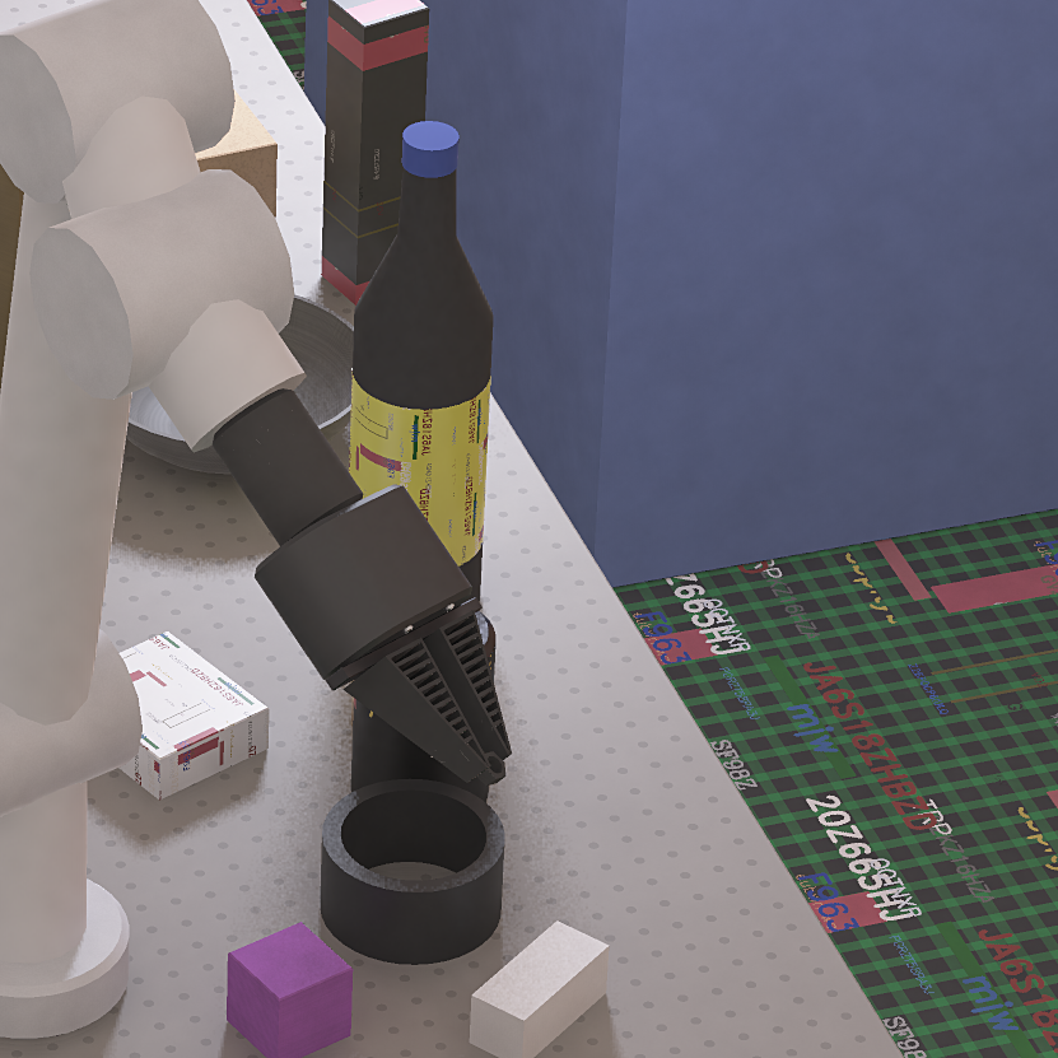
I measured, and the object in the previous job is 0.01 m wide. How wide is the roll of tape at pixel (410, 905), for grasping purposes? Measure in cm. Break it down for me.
Depth ≈ 313.7 cm
Edges: (322, 867), (502, 876)
Apparent span = √((502 - 322)² + (876 - 867)²) = 180 px
Focal length ≈ 6070 px
Physical span = depth × apparent span / focal length = 313.7 × 180 / 6070 = 9.3 cm
